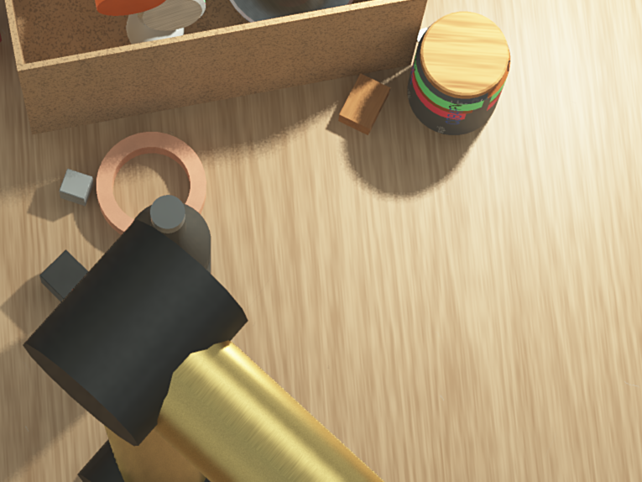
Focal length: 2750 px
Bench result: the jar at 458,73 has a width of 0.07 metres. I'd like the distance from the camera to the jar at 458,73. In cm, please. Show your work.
Real size = 7.0 cm (as stated)
Edge pixels: (414, 58), (502, 87)
Size in pixels = sqrt((502 - 414)**2 + (87 - 58)**2) = 93 px
Distance = focal length * real size / size in pixels = 2750 * 7.0 / 93 = 207.0 cm
